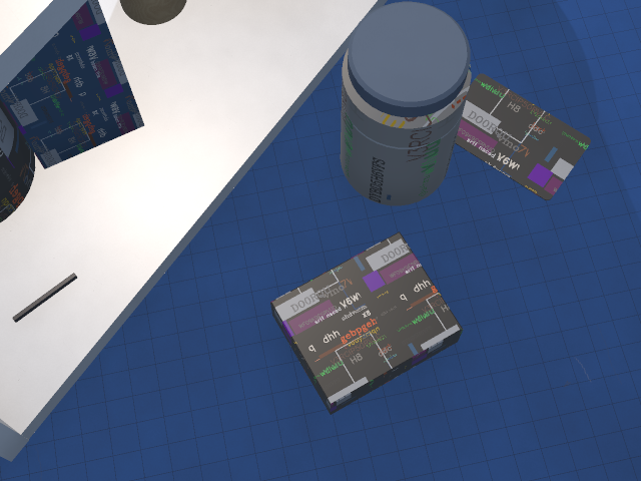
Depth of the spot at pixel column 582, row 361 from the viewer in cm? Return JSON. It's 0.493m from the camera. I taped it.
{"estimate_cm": 49.3}
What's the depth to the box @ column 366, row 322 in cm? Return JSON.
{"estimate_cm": 47.6}
